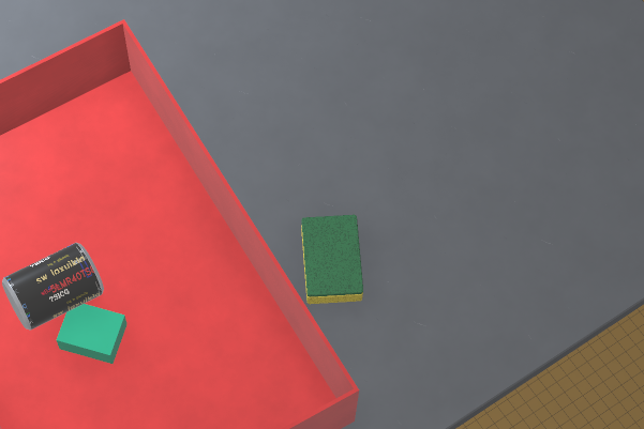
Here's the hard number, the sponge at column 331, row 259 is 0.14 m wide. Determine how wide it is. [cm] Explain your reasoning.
Real size = 14.0 cm (given)
No estimate is needed, so the answer is 14.0 cm.
